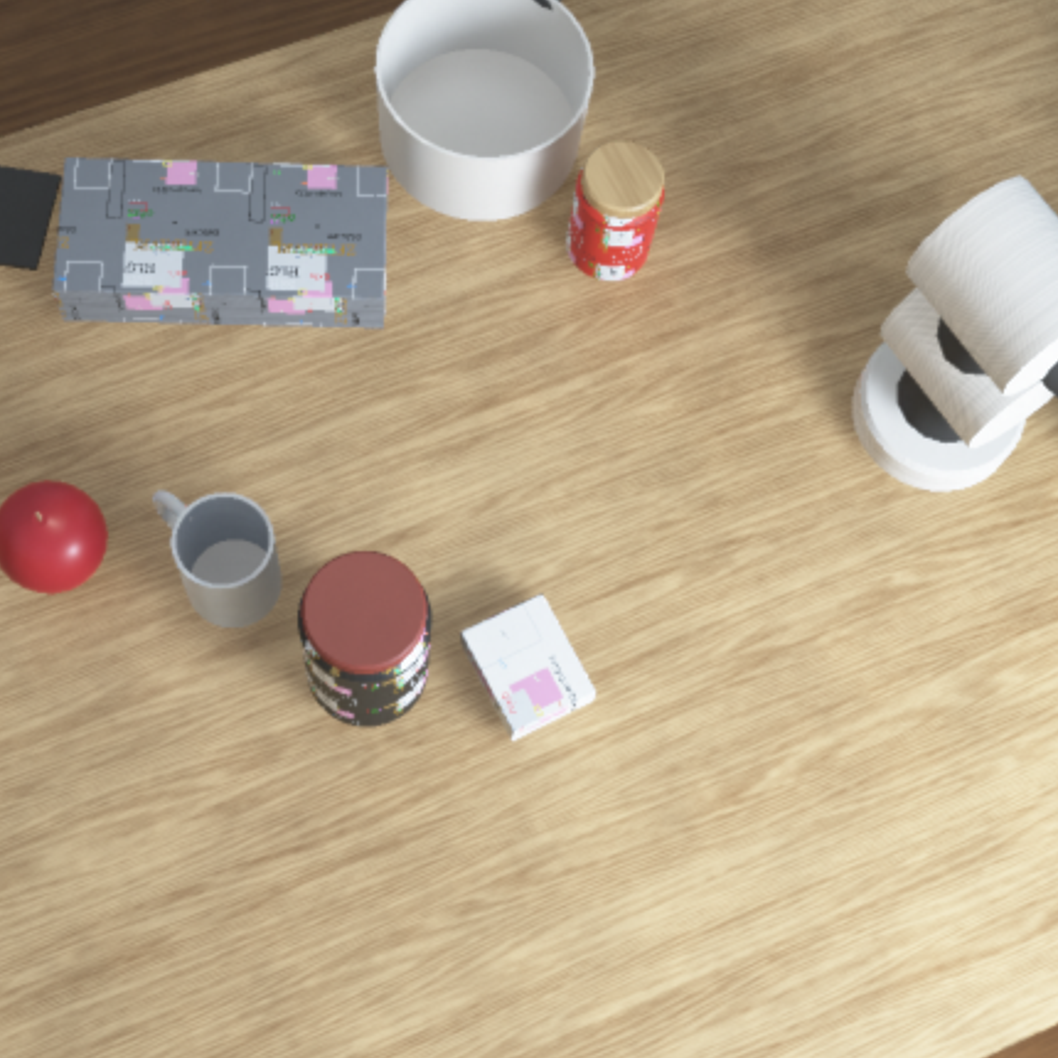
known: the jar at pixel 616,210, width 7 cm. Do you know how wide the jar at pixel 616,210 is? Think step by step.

Actual span ≈ 7.0 cm, as given
Answer: 7.0 cm
